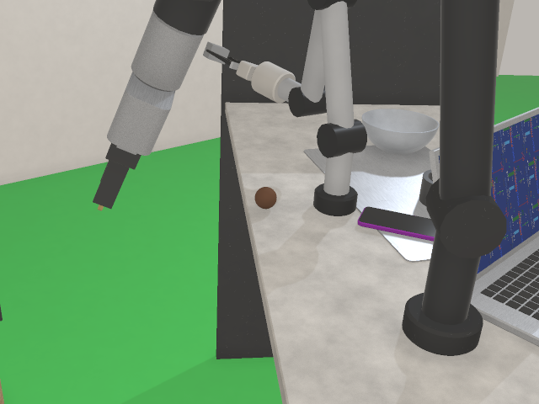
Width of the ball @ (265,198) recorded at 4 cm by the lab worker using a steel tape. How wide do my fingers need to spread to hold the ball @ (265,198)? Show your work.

Physical size: about 4.0 cm, as given
No estimate is needed, so the answer is 4.0 cm.
